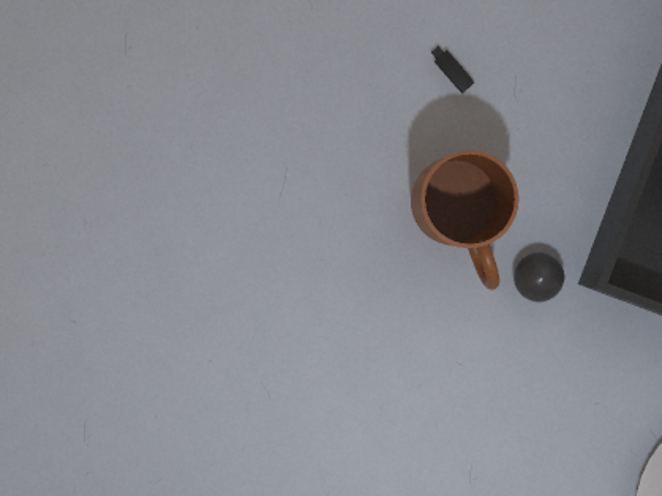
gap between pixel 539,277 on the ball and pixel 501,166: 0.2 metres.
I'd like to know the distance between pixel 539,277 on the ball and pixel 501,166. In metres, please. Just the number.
0.2

